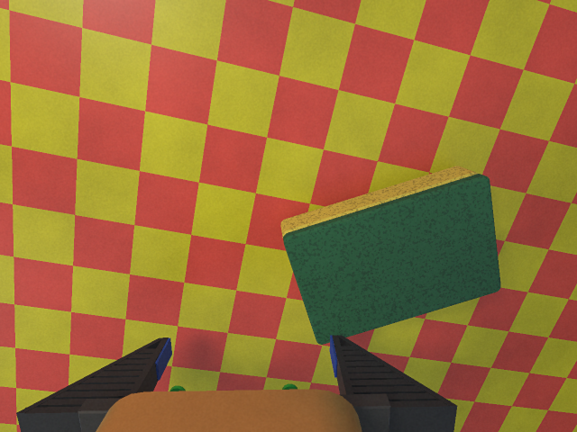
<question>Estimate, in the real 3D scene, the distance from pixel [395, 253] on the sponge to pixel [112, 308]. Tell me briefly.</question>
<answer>As the crow flies, pixel [395, 253] on the sponge to pixel [112, 308] is 14 cm.</answer>
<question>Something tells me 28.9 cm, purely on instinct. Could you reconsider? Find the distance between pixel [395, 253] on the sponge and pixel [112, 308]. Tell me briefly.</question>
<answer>From pixel [395, 253] on the sponge to pixel [112, 308] it is 14 cm.</answer>
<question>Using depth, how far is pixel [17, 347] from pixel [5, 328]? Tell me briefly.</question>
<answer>As the crow flies, pixel [17, 347] to pixel [5, 328] is 1.2 cm.</answer>
